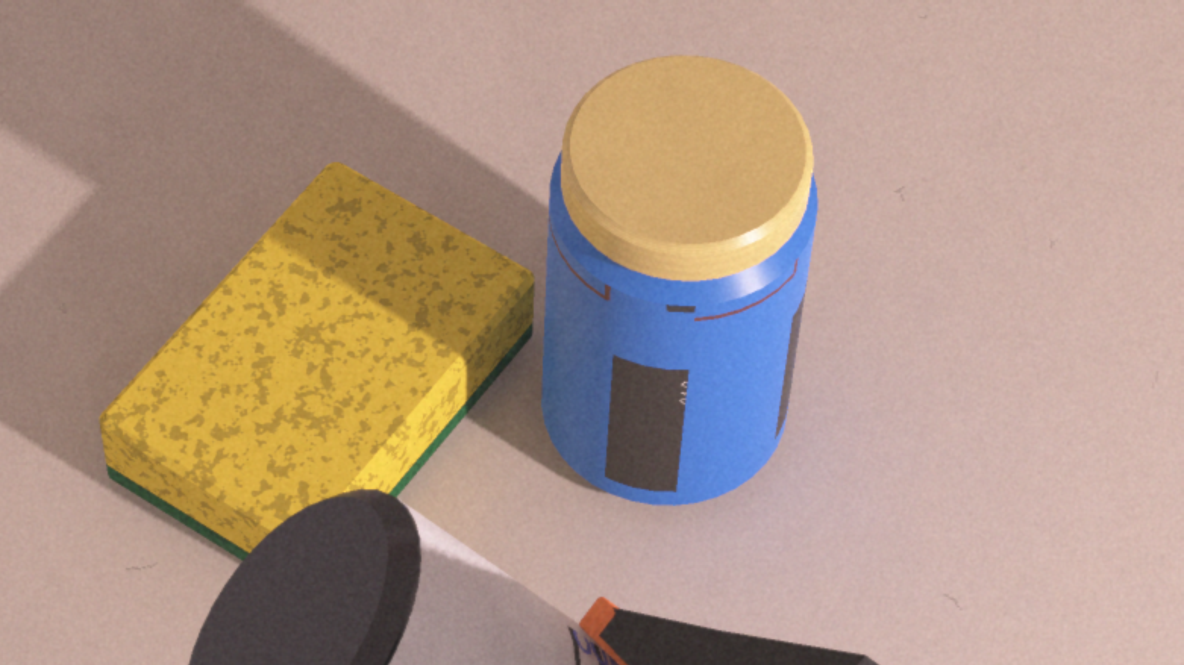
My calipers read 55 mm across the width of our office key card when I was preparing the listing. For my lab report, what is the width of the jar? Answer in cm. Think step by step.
Distance from the camera ~ 89.0 cm
Edges: (546, 275), (805, 285)
Apparent span = sqrt((805 - 546)**2 + (285 - 275)**2) = 259 px
Focal length ~ 3440 px
Physical span = distance from the camera * apparent span / focal length = 89.0 * 259 / 3440 = 6.7 cm
